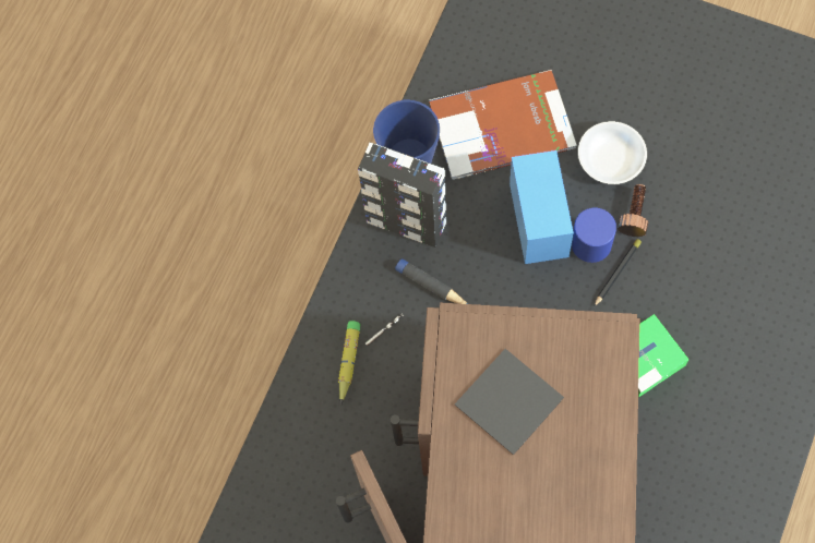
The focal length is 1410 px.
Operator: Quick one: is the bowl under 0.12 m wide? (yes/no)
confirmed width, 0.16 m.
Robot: no
